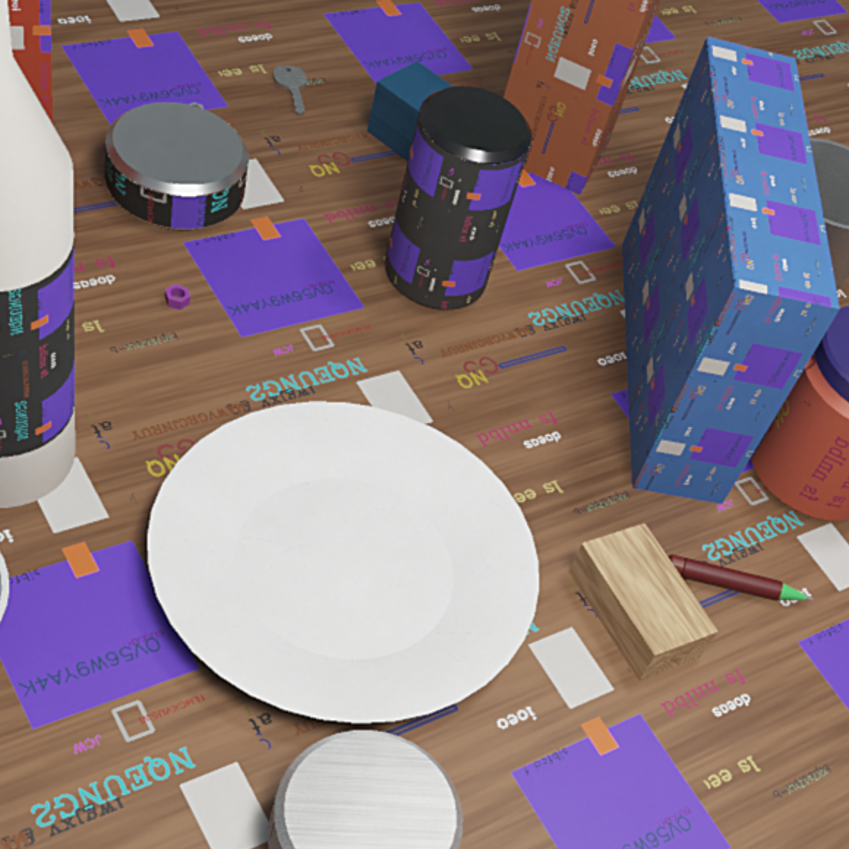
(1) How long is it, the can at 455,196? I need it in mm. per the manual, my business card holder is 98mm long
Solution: 132 millimeters.
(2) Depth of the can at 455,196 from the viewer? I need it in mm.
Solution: 780 millimeters.
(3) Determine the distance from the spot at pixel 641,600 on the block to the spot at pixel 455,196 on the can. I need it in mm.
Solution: 256 millimeters.
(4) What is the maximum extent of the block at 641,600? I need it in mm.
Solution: 81 millimeters.
